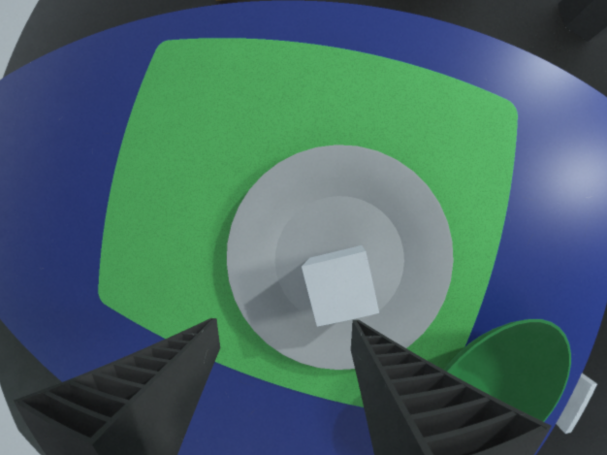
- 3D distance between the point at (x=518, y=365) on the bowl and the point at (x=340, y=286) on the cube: 0.252 m.
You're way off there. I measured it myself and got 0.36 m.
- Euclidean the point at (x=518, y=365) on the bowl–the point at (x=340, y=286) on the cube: 0.36 m.
